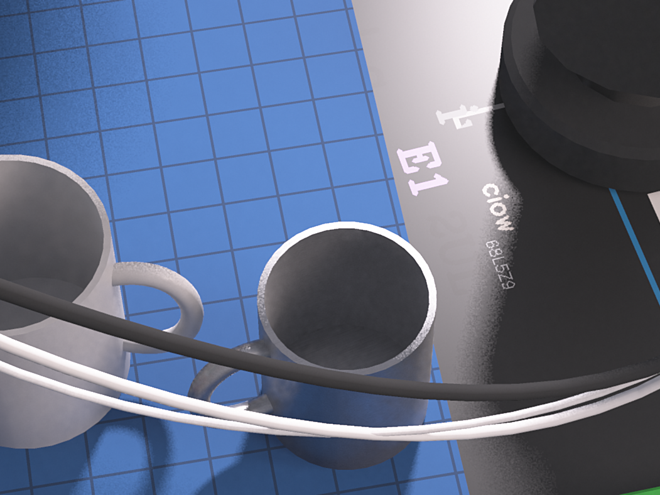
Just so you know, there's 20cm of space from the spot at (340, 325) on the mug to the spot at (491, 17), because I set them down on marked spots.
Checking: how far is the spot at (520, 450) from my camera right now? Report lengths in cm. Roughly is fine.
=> 94cm
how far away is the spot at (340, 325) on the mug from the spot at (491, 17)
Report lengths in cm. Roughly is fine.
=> 20cm
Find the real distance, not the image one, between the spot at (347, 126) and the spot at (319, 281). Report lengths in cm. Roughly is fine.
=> 13cm
